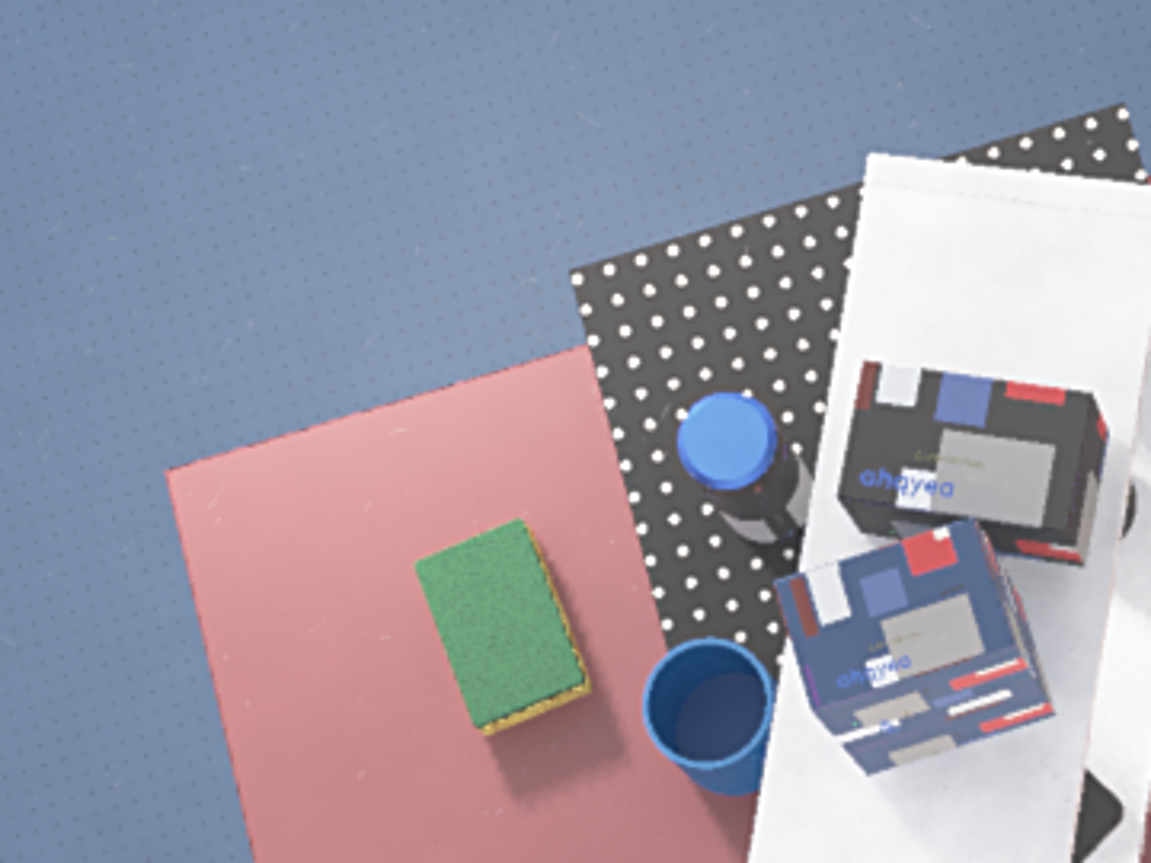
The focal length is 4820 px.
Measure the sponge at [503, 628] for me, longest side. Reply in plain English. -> Approximately 0.11 metres.
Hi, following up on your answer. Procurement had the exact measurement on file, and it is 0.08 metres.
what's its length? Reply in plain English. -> From what you told me, 0.08 metres.
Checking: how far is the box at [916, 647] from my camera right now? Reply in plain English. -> The depth is 1.66 metres.
